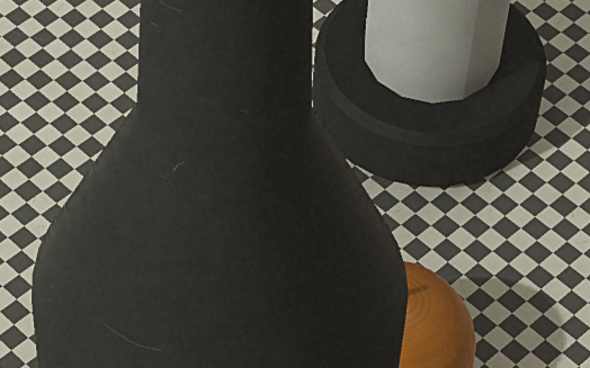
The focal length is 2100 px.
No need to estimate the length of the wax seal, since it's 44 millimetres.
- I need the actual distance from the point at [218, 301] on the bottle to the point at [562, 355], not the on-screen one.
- 496 millimetres
